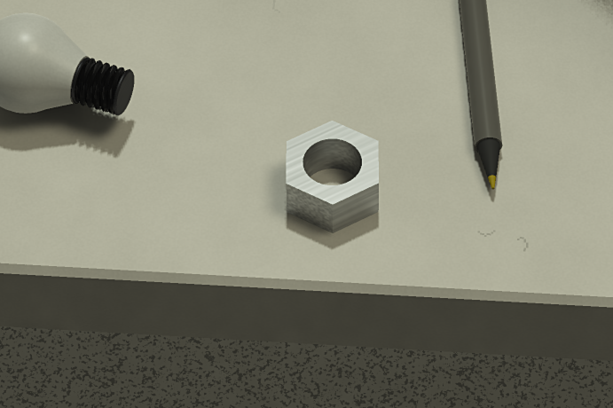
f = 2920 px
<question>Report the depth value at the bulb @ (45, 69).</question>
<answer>About 0.819 m.</answer>
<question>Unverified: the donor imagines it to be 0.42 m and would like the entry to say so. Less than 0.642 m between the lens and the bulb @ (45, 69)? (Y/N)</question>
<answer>N</answer>
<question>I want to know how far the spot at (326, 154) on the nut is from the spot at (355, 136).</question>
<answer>Somewhere around 0.011 m.</answer>
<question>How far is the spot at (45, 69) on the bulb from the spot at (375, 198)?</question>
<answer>It's about 0.1 m.</answer>
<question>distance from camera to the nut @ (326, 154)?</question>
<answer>Its depth is about 0.82 m.</answer>
